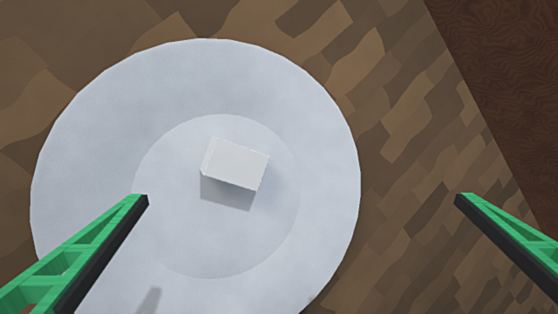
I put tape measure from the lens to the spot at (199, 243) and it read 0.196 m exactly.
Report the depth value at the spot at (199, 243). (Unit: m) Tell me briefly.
That's 0.196 m.
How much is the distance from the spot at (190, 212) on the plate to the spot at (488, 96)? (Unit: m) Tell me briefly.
Straight line: 0.66 m.
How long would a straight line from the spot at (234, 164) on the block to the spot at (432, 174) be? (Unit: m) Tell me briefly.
It comes to 0.207 m.
